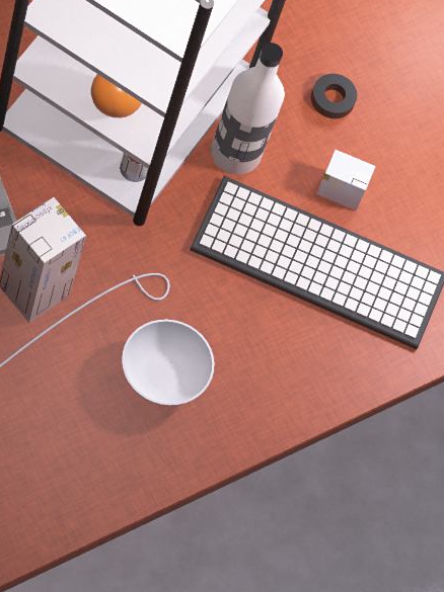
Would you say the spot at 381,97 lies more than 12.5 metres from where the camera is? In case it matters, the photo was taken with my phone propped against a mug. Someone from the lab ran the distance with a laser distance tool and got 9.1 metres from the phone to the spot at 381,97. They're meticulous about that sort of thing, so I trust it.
No

